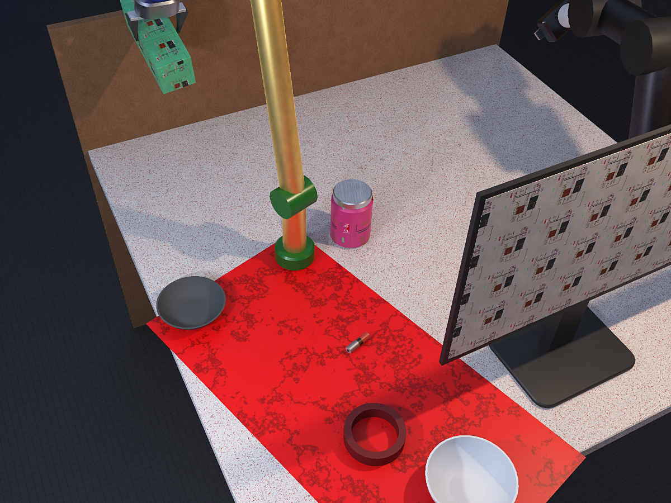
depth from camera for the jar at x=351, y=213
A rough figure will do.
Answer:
The jar at x=351, y=213 is at a depth of 138 cm.
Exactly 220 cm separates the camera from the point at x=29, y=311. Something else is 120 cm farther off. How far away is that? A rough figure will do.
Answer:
That would be 340 cm.
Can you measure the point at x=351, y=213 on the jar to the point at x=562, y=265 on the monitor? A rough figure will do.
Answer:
Measured point to point, the point at x=351, y=213 on the jar and the point at x=562, y=265 on the monitor are 46 cm apart.
